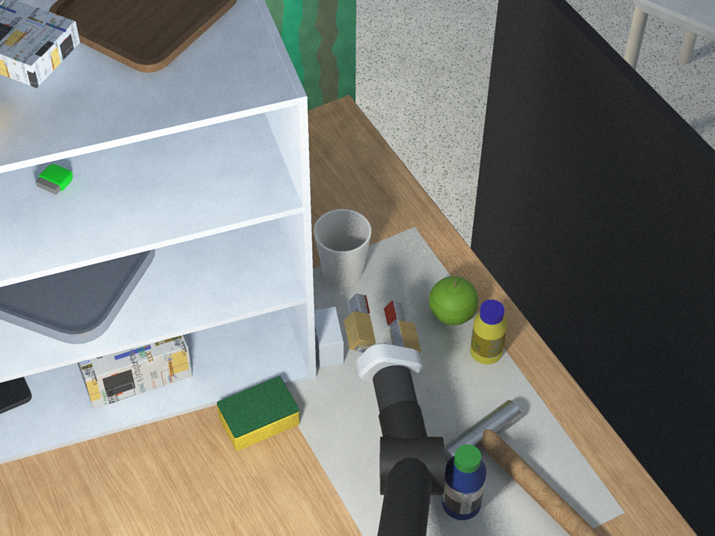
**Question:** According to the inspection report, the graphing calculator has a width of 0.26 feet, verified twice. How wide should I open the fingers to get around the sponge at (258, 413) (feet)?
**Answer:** 0.2

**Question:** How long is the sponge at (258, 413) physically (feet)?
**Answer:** 0.3

